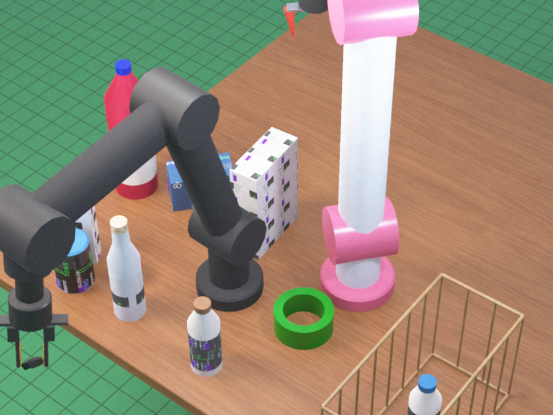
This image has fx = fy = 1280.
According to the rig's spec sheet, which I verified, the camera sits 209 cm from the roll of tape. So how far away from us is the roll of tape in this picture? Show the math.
Distance from the camera = 209.0 cm (as stated)
Answer: 209.0 cm
